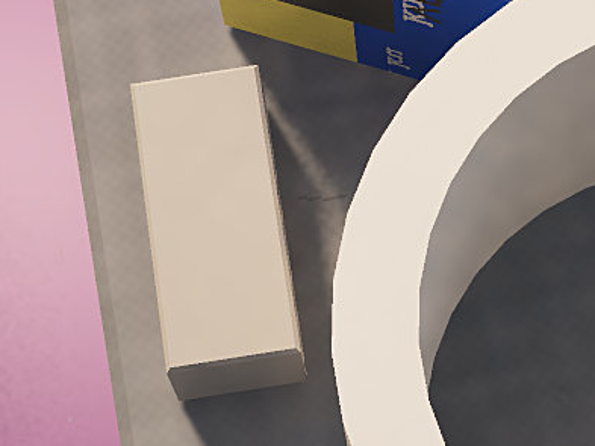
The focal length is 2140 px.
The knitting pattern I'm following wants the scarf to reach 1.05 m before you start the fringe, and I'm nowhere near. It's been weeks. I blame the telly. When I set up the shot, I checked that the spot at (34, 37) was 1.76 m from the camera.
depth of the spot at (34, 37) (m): 1.76
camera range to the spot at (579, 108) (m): 0.37
